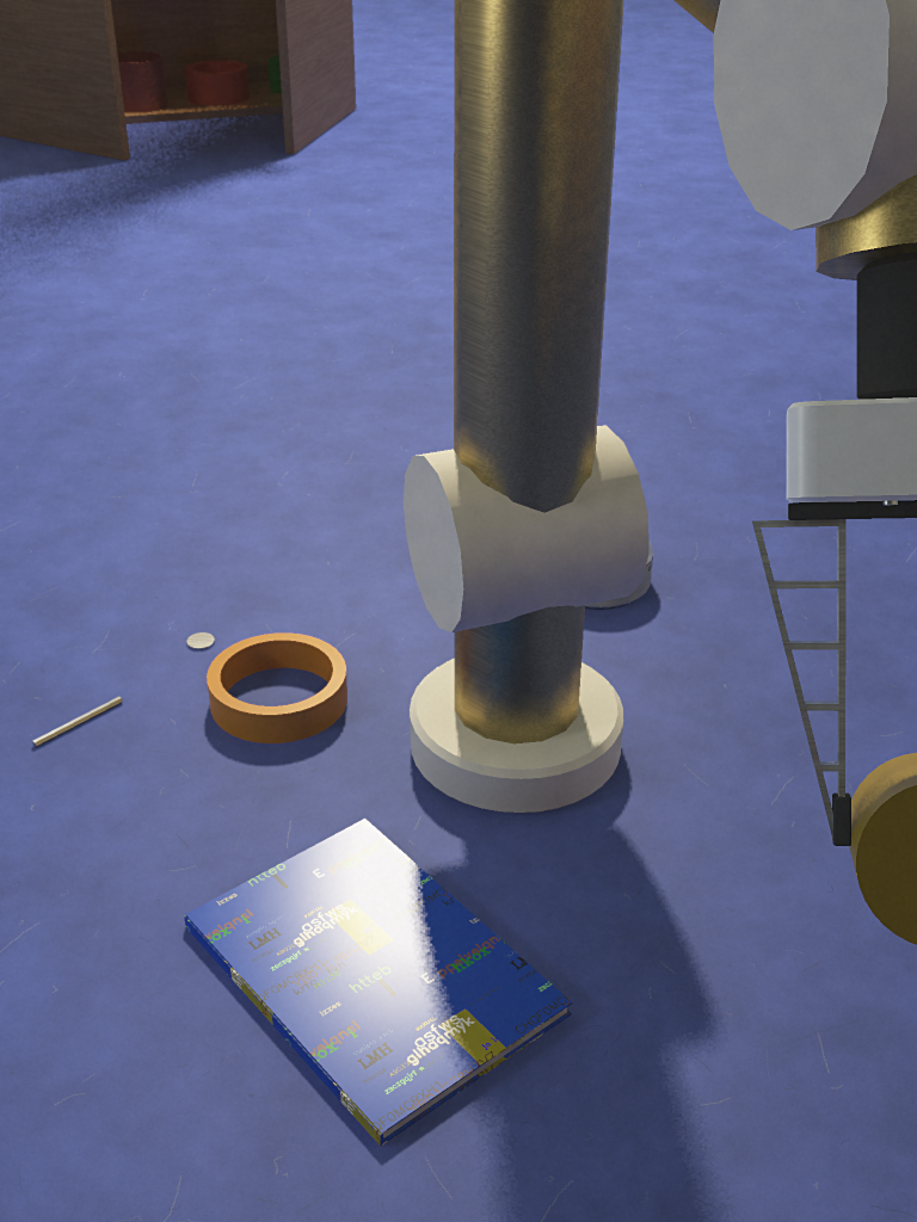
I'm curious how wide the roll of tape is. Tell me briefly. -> The roll of tape: about 9.1 cm.
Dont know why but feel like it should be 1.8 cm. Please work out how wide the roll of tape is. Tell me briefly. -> The roll of tape: about 9.1 cm.
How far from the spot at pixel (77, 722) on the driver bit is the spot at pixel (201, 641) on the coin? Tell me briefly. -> Somewhere around 11.8 cm.
